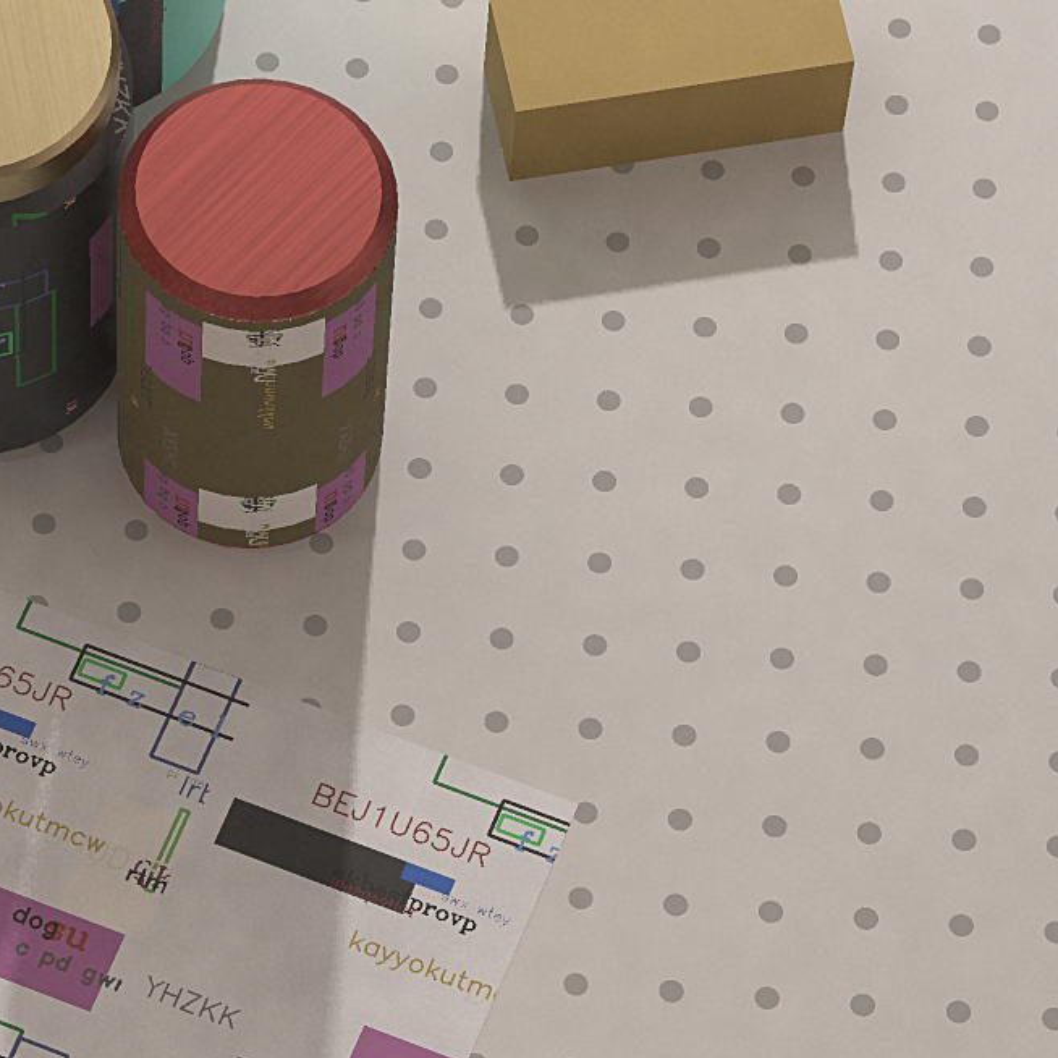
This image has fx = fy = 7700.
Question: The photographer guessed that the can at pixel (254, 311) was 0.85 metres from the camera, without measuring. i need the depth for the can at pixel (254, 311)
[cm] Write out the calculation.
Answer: Physical size ≈ 6.5 cm
Edges: (119, 312), (390, 315)
Size in pixels = √((390 − 119)² + (315 − 312)²) = 271 px
Distance = focal length × physical size / size in pixels = 7700 × 6.5 / 271 = 184.7 cm
